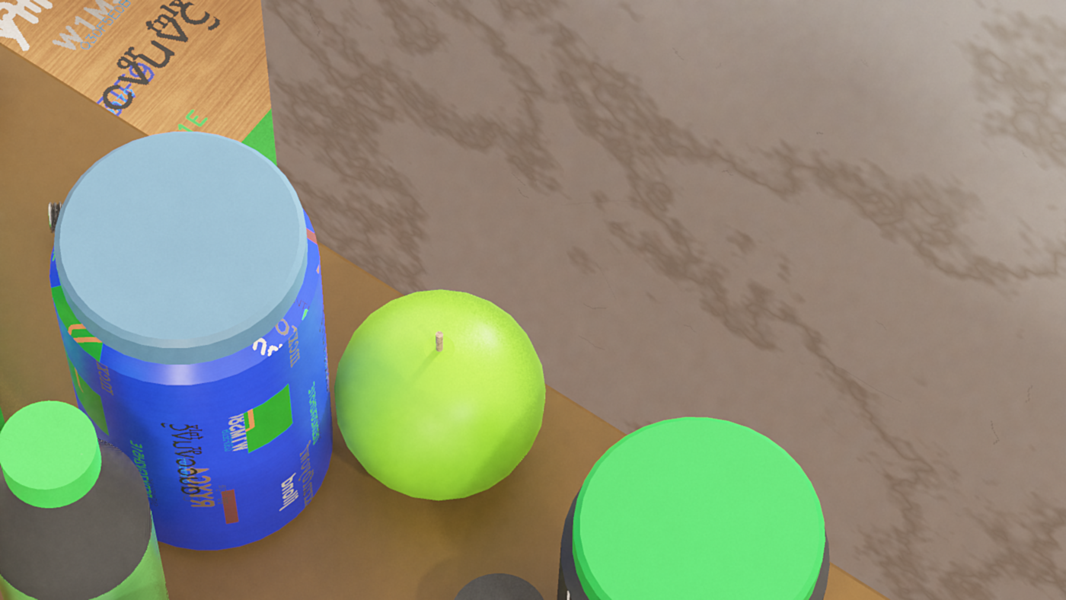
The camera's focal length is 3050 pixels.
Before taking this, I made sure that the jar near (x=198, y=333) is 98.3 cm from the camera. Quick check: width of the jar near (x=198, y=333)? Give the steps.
Distance = 98.3 cm (as stated)
Edges: (67, 359), (323, 322)
Span in pixels = sqrt((323 - 67)^2 + (359 - 322)^2) = 259 px
Physical span = distance * span in pixels / focal length = 98.3 * 259 / 3050 = 8.3 cm
